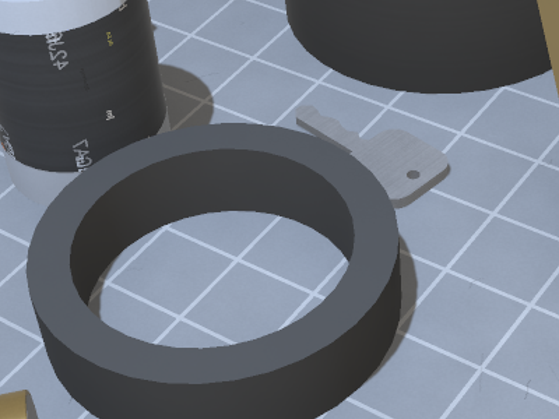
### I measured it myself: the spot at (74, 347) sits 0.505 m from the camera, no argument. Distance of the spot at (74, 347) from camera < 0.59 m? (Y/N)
Y

